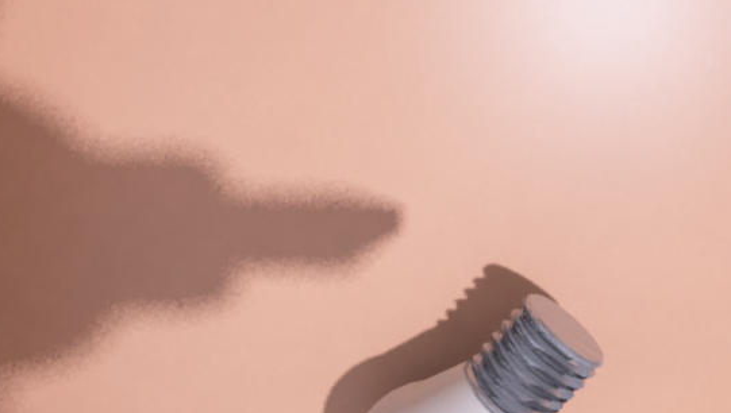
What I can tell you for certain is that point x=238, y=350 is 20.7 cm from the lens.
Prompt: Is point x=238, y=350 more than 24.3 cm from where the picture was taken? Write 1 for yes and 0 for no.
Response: 0

